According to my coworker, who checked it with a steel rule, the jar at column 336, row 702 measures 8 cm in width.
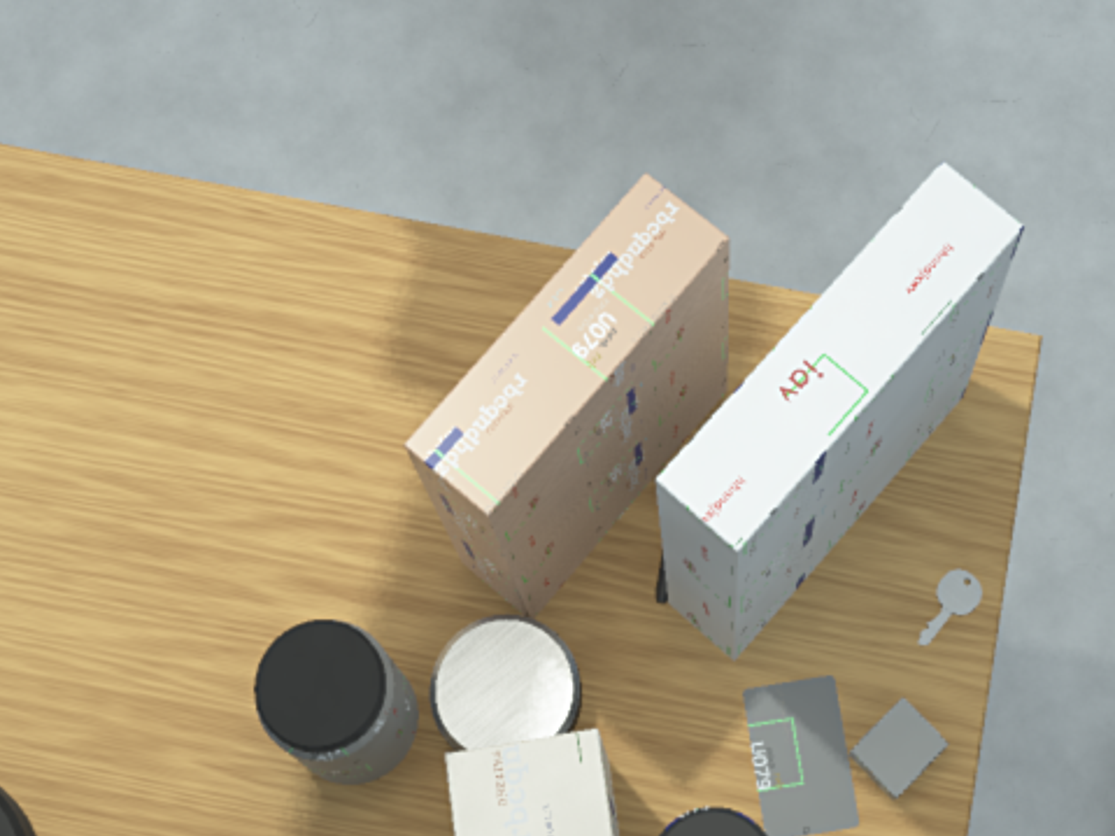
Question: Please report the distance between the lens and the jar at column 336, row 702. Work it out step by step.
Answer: Real span: about 8.0 cm, as given
Opposite edges: (287, 750), (385, 653)
Apparent span = sqrt((385 - 287)^2 + (750 - 653)^2) = 138 px
Focal length: about 2410 px
Depth = focal length * real span / apparent span = 2410 * 8.0 / 138 = 139.7 cm
